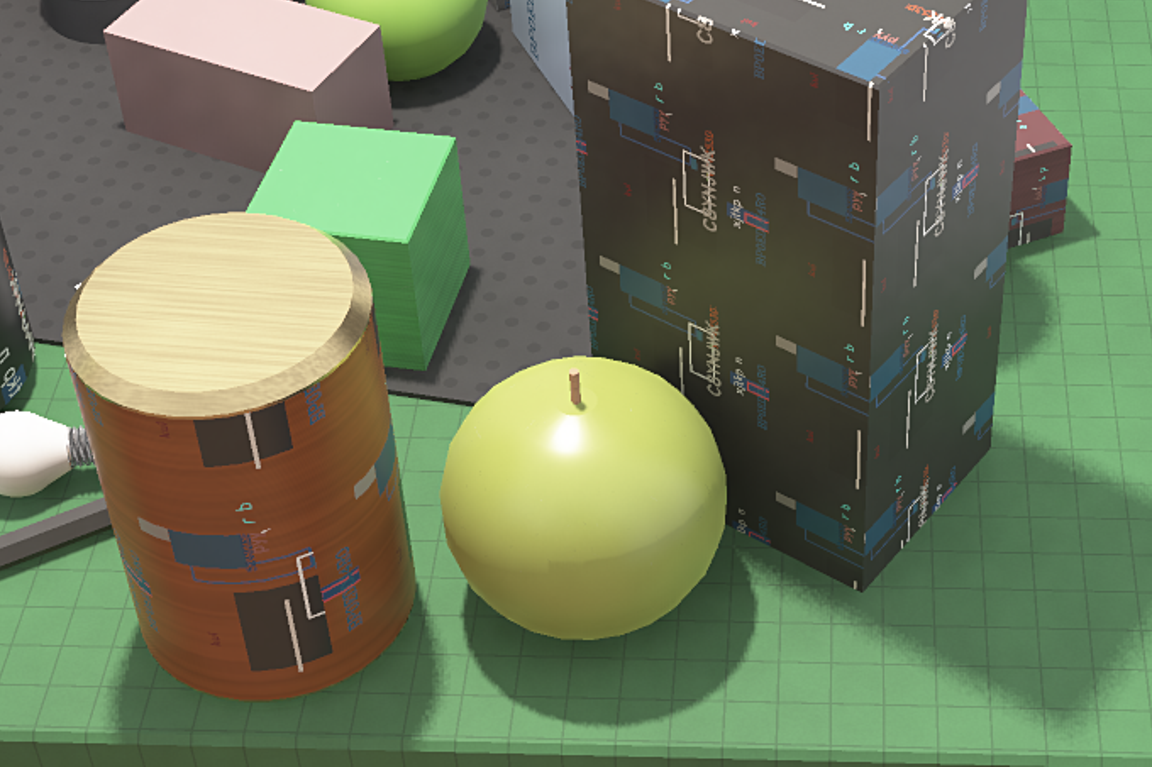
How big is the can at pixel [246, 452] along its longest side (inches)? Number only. 5
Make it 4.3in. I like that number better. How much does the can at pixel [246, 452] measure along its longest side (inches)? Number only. 5
